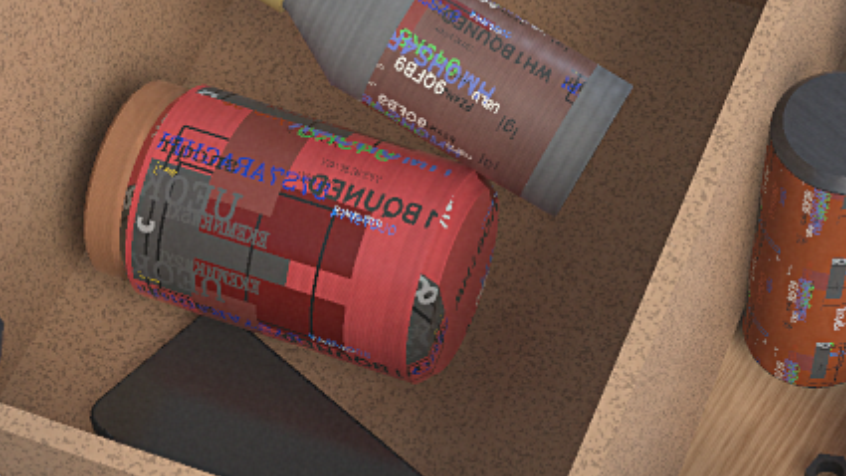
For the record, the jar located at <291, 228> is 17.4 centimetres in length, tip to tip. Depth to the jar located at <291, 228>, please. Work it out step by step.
Actual size = 17.4 cm, as given
Edges: (97, 162), (483, 288)
Size in pixels = √((483 − 97)² + (288 − 162)²) = 406 px
Focal length ≈ 2290 px
Distance from the camera = focal length × actual size / size in pixels = 2290 × 17.4 / 406 = 98.1 cm
